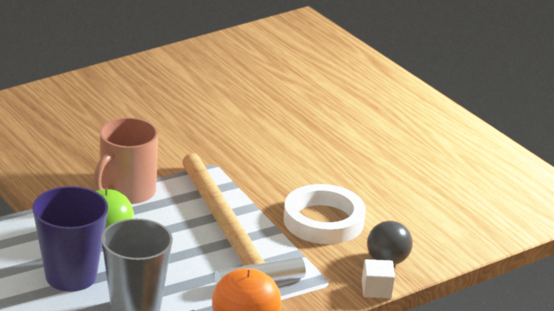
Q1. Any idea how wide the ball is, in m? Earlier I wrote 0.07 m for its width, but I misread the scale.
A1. 0.06

